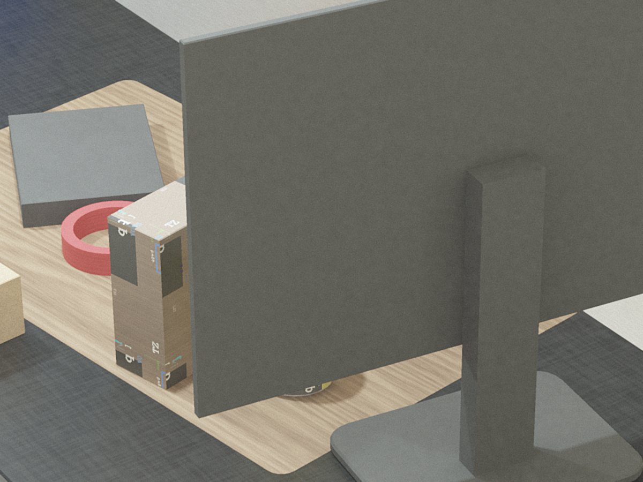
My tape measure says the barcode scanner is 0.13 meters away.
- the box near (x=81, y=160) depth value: 2.41 meters
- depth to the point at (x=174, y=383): 2.12 meters
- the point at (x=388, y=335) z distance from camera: 1.91 meters
